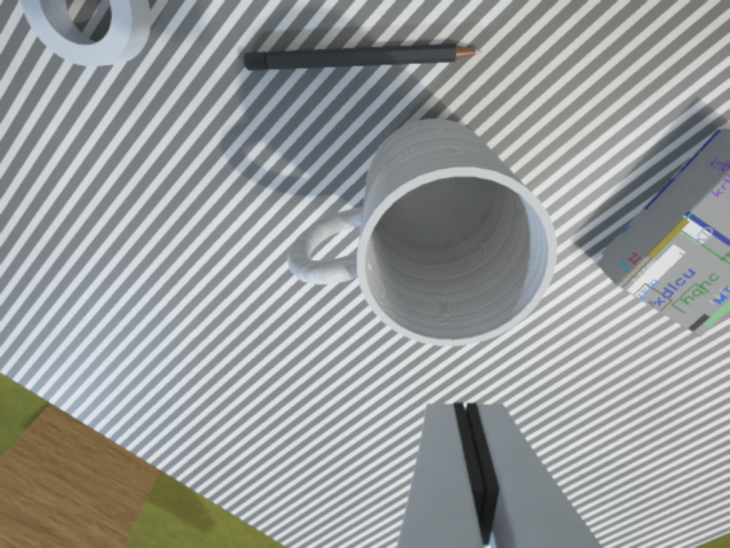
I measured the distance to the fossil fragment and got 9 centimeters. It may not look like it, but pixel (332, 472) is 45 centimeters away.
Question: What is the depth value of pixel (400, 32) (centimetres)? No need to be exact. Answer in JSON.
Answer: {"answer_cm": 27}

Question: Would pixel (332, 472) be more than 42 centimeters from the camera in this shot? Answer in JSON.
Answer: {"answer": true}

